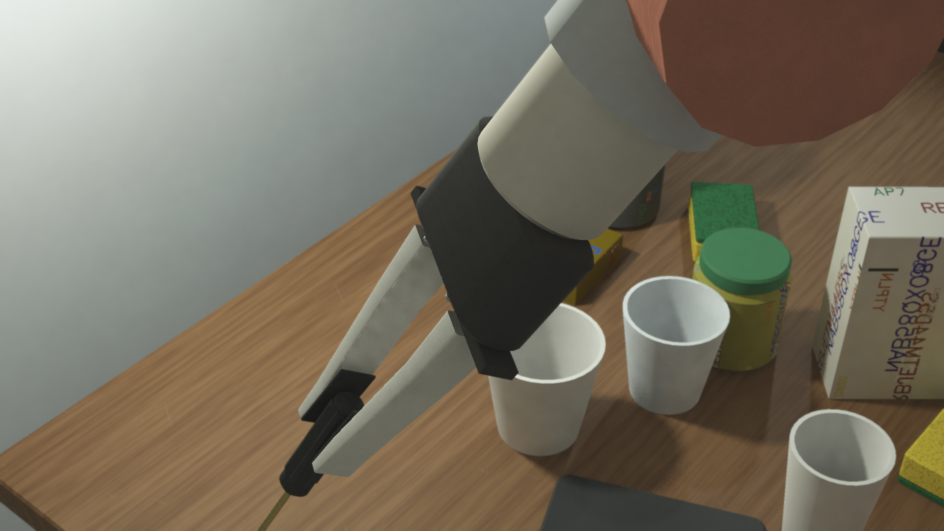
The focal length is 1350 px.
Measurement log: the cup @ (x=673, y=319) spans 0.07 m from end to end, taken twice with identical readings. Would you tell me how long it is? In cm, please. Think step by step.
True size = 7.0 cm (given)
There's nothing to calculate: the length is 7.0 cm.
